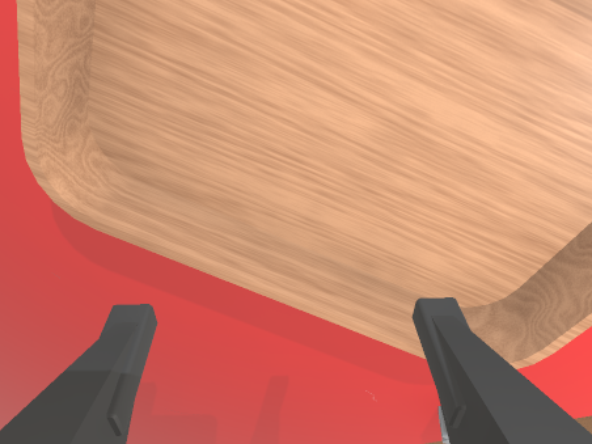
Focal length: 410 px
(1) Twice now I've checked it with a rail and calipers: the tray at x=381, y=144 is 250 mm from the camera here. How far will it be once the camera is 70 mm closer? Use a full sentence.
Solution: Going by the figure you gave, it's 180 mm.
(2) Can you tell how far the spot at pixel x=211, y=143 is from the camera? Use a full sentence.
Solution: Seen from the camera, the spot at pixel x=211, y=143 lies at a depth of 265 mm.
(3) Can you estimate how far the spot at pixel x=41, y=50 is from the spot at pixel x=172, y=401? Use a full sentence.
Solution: The spot at pixel x=172, y=401 and the spot at pixel x=41, y=50 are 401 mm apart.
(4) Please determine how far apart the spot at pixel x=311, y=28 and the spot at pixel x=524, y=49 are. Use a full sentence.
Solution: Measured in 3D, the distance from the spot at pixel x=311, y=28 to the spot at pixel x=524, y=49 is 109 mm.
